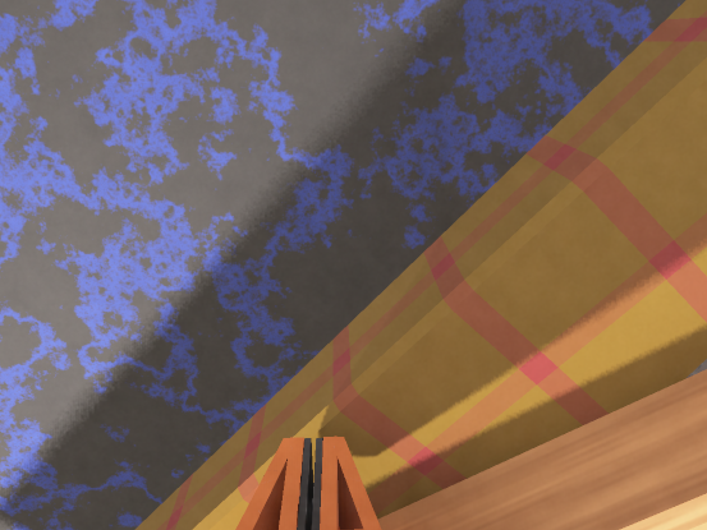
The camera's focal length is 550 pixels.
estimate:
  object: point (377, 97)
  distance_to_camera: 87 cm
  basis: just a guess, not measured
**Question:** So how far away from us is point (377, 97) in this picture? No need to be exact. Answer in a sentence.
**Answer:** The distance between the lens and point (377, 97) is 83 cm.

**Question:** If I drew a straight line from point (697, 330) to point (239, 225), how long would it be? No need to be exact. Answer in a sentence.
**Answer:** The straight-line distance between point (697, 330) and point (239, 225) is 84 cm.

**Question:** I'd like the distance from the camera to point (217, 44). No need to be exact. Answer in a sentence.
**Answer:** The z-distance from the camera to point (217, 44) is 80 cm.

